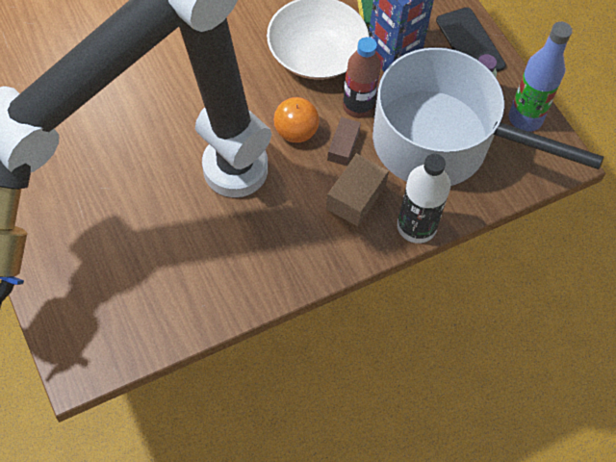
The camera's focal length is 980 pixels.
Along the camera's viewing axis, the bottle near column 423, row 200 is 1.435 metres out.
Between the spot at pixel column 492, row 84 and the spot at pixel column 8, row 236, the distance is 0.793 metres.
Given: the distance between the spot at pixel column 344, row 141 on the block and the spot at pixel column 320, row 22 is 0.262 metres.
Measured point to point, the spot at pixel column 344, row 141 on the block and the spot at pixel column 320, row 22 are 0.262 metres apart.
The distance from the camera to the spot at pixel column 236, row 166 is 1.484 metres.
